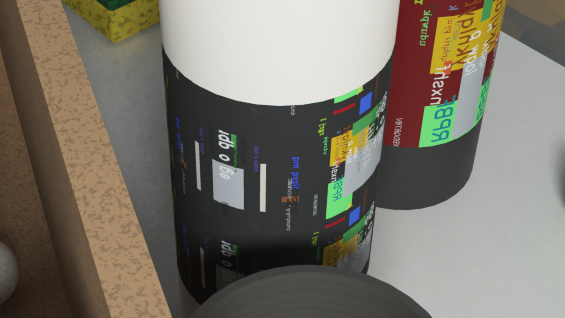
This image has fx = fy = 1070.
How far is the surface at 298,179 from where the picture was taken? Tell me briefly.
The surface at 298,179 sits 34.3 cm from the camera.
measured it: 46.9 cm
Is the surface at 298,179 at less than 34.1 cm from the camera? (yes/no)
No
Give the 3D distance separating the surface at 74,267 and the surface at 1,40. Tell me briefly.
As the crow flies, the surface at 74,267 to the surface at 1,40 is 30.6 cm.
